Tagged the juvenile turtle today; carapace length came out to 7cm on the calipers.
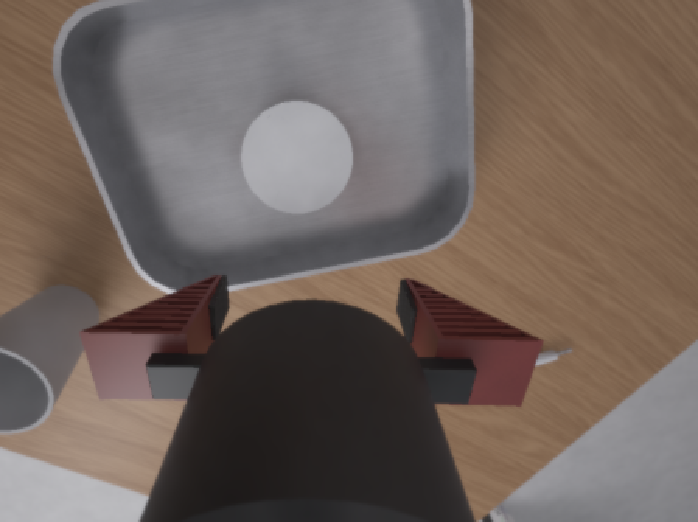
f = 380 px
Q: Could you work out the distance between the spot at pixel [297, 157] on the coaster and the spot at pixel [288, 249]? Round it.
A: around 8cm
